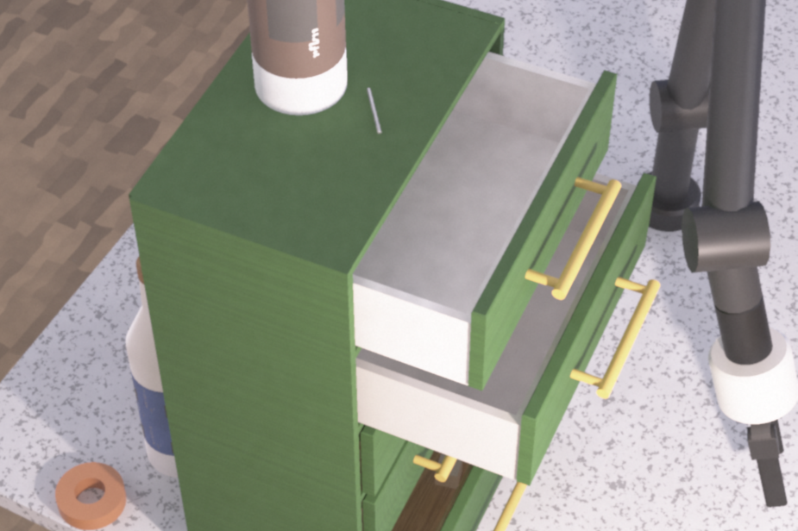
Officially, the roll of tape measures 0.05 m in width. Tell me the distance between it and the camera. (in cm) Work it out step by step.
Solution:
Physical span ≈ 5.0 cm (your figure)
Opposite edges: (57, 504), (124, 487)
Apparent span = √((124 - 57)² + (504 - 487)²) = 69 px
Focal length ≈ 1770 px
Depth = focal length × physical span / apparent span = 1770 × 5.0 / 69 = 128.3 cm
